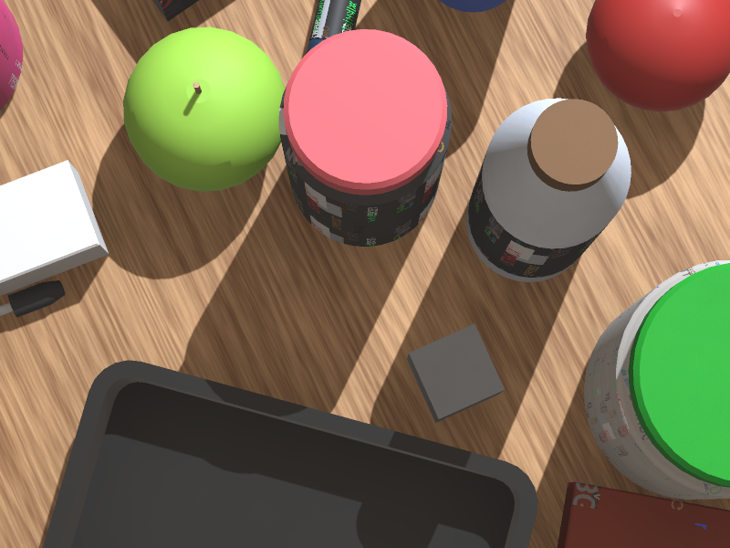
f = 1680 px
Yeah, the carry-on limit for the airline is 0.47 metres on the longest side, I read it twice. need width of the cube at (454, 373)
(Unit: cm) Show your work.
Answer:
Depth: about 69.6 cm
Opposite edges: (420, 388), (489, 357)
Apparent size = sqrt((489 - 420)^2 + (388 - 357)^2) = 76 px
Actual size = depth * apparent size / focal length = 69.6 * 76 / 1680 = 3.1 cm
